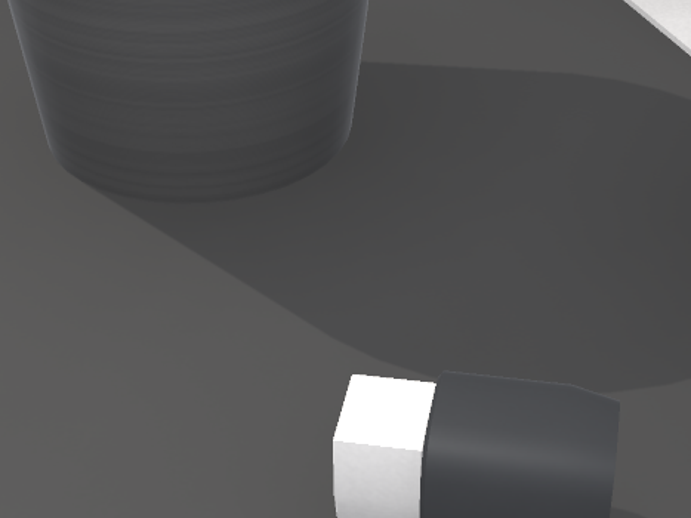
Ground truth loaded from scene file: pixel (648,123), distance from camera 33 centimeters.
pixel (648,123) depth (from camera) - 33 centimeters
